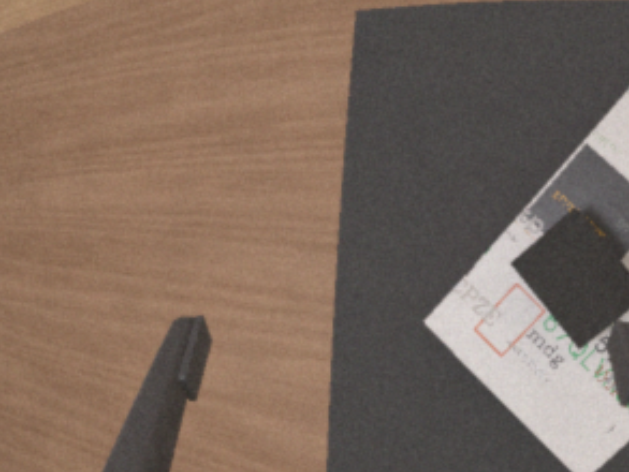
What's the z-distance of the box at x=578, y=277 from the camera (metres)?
Its depth is about 0.341 m.

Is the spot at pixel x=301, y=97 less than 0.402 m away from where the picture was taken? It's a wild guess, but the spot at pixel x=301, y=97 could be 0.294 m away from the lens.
no

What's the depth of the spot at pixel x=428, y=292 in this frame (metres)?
I'd say 0.455 m.

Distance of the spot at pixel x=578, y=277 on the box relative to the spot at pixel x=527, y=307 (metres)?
That's roughly 0.058 m.

